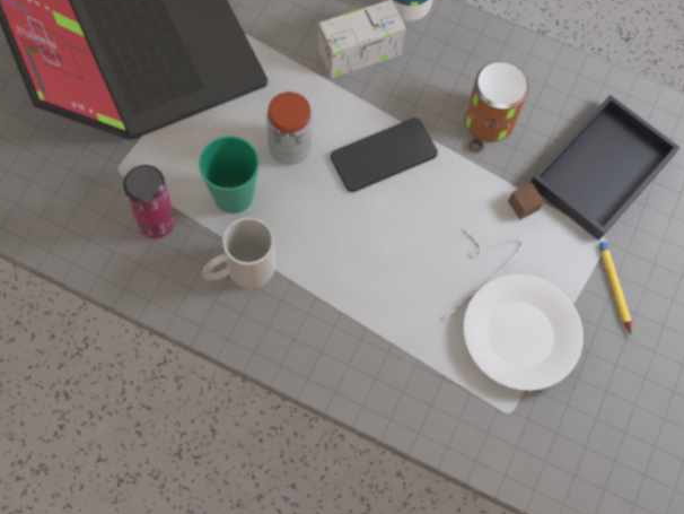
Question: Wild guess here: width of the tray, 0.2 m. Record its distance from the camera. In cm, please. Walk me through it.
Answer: Physical size: about 13.1 cm
Endpoints: (571, 136), (638, 195)
Size in pixels = sqrt((638 - 571)^2 + (195 - 136)^2) = 89 px
Focal length: about 1030 px
Distance from the camera = focal length * physical size / size in pixels = 1030 * 13.1 / 89 = 151.6 cm
